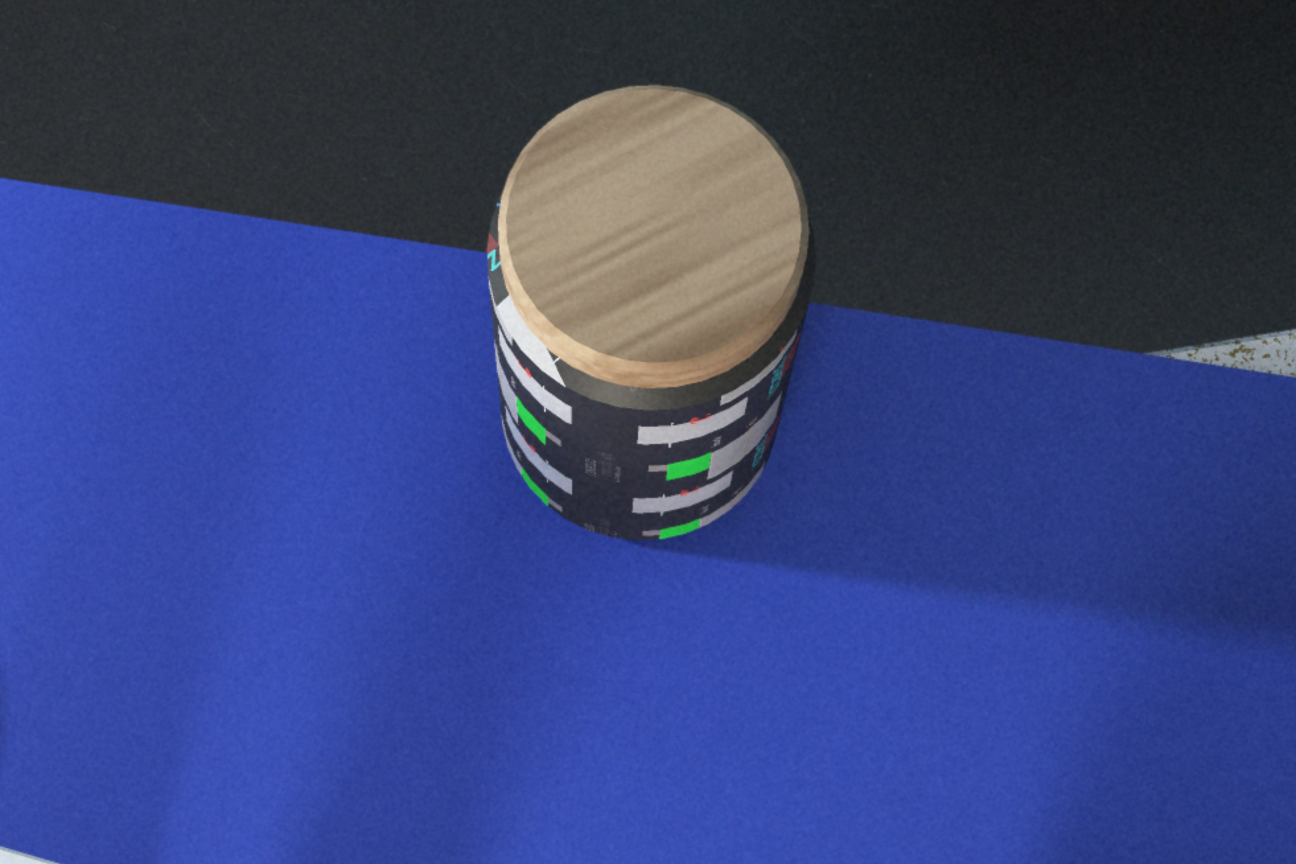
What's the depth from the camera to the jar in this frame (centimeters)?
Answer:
58.9 cm.
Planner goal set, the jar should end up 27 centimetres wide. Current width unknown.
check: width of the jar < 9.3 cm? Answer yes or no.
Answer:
Yes.
